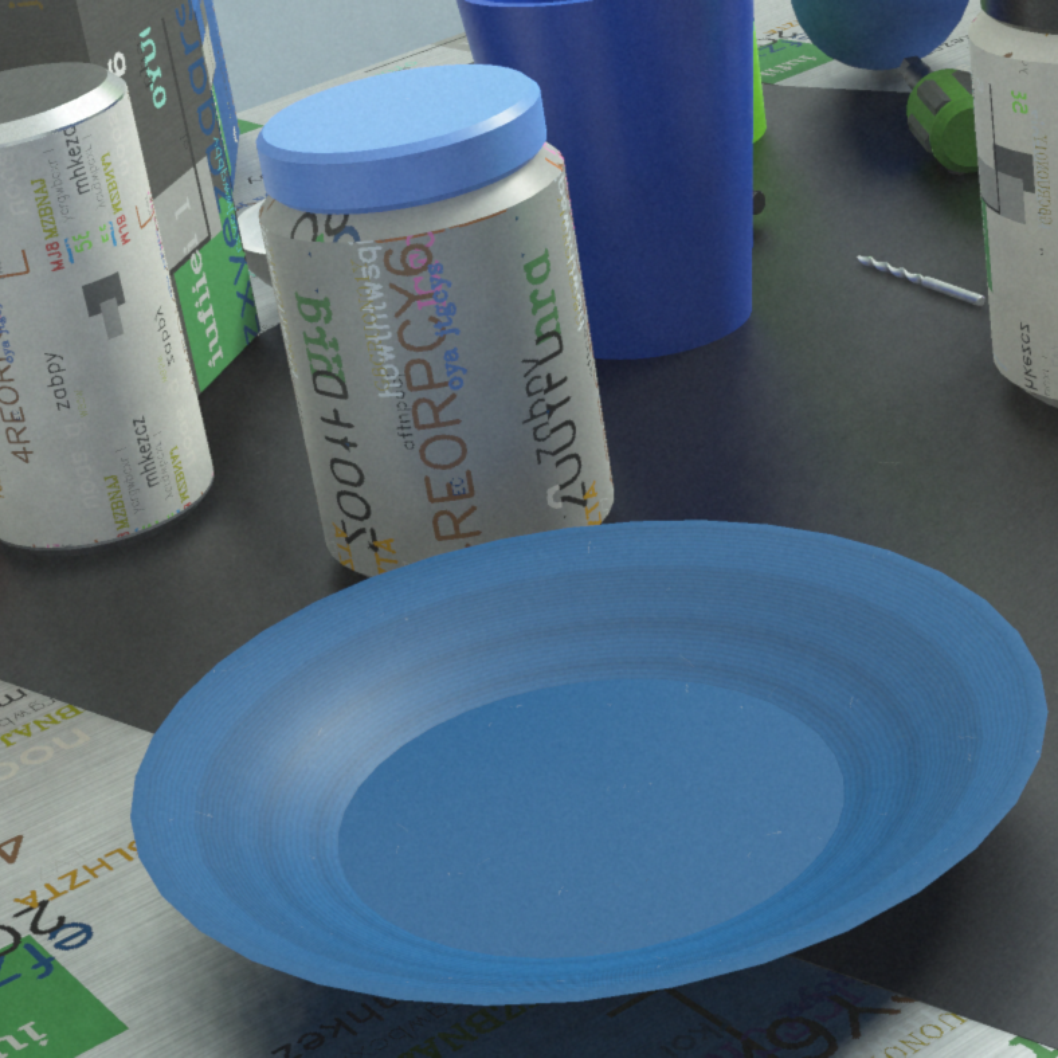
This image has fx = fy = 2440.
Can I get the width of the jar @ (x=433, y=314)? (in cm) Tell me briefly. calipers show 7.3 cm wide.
7.3 cm wide.
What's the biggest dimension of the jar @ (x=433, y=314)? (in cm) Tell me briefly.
11.8 cm.
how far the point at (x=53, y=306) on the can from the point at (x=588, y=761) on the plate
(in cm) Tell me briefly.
Straight line: 20.3 cm.
